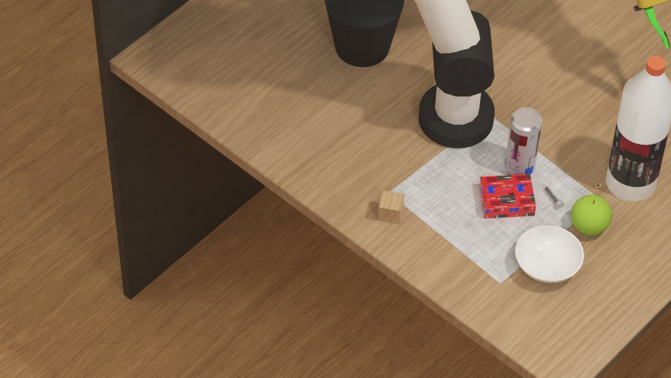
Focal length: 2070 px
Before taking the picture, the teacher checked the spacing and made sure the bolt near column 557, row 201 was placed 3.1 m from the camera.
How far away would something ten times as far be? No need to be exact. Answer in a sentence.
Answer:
That would be 31 m.
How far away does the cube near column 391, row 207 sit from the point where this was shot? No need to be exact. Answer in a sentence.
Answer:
Along the camera's viewing axis, the cube near column 391, row 207 is 3.1 m out.
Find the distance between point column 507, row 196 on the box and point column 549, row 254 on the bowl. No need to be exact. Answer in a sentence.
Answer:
As the crow flies, point column 507, row 196 on the box to point column 549, row 254 on the bowl is 0.1 m.
